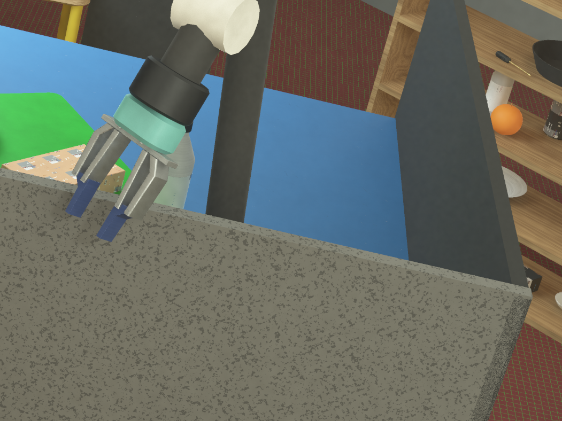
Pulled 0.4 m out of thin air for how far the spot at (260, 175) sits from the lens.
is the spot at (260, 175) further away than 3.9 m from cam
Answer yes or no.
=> No.
